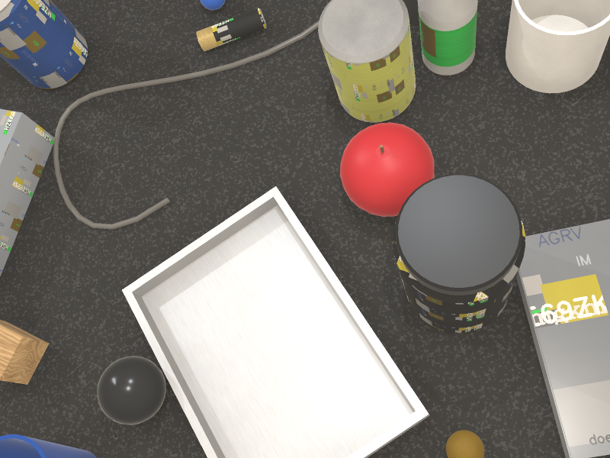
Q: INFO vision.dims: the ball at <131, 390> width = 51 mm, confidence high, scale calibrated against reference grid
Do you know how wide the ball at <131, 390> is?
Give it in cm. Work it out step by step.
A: Physical size ~ 5.1 cm, as given
There's nothing to calculate: the width is 5.1 cm.
